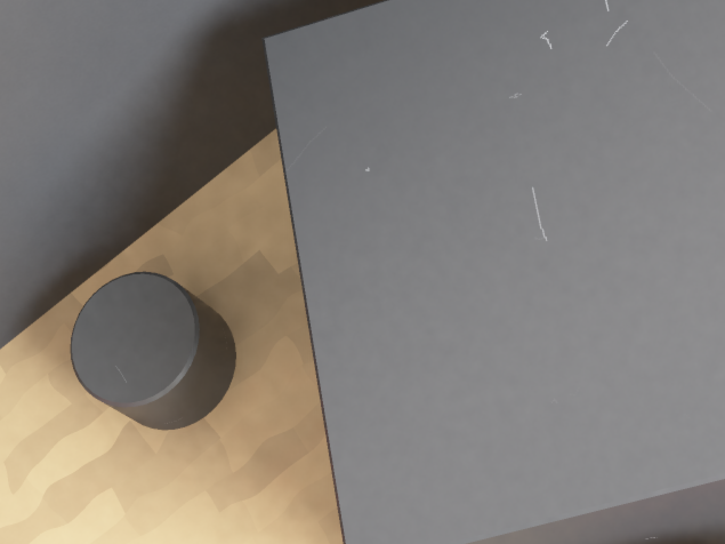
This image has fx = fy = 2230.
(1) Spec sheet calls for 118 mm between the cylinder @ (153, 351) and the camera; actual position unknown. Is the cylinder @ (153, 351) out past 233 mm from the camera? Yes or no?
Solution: yes
